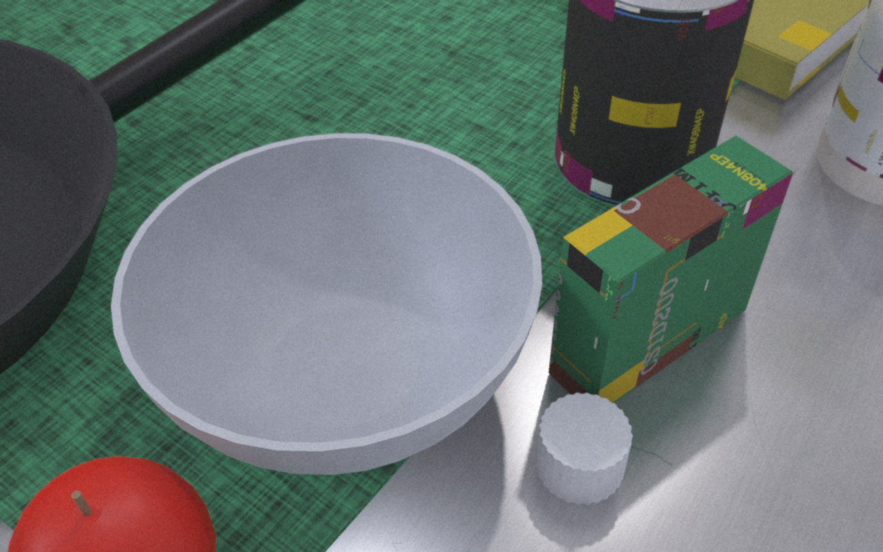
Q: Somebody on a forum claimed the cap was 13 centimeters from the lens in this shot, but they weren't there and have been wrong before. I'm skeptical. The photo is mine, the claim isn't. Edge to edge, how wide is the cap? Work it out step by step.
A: Depth ≈ 31.4 cm
Edge pixels: (537, 443), (628, 453)
Size in the image = √((628 − 537)² + (453 − 443)²) = 92 px
Focal length ≈ 920 px
Real size = depth × size in the image ÷ focal length = 31.4 × 92 ÷ 920 = 3.1 cm
